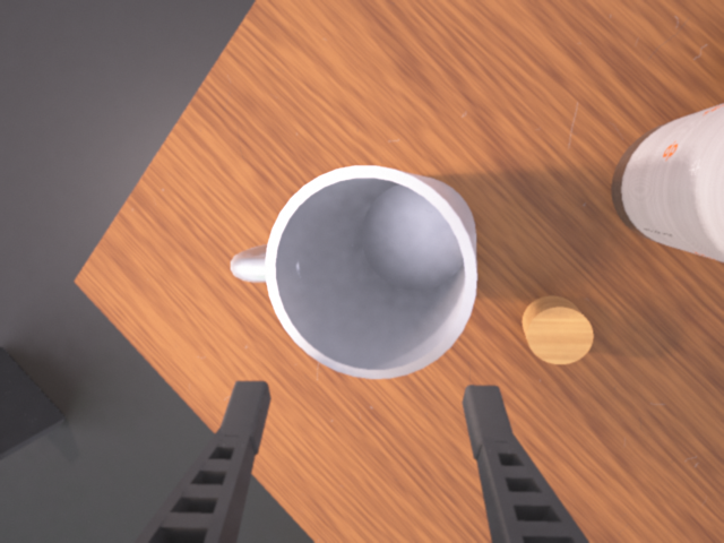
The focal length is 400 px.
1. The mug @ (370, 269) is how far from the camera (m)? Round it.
0.23
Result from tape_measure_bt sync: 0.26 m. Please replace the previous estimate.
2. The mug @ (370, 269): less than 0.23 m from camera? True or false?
false
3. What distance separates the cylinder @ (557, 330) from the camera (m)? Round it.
0.22
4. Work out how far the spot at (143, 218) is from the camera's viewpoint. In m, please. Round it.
0.31
